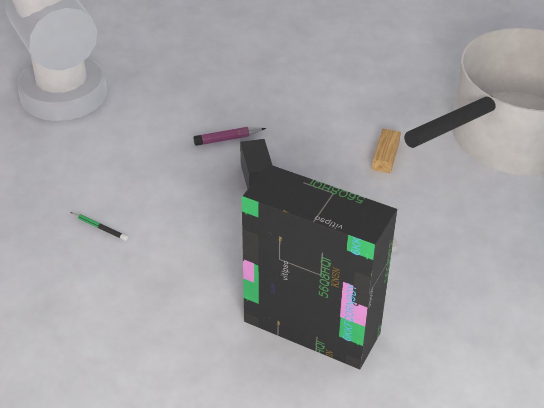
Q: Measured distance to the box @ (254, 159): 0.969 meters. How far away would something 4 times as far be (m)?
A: Going by the figure you gave, it's 3.876 meters.
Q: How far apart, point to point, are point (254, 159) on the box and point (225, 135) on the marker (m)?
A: It comes to 0.078 meters.
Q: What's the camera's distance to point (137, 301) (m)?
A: It's 0.871 meters away.
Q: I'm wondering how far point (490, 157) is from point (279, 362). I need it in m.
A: Straight line: 0.344 meters.
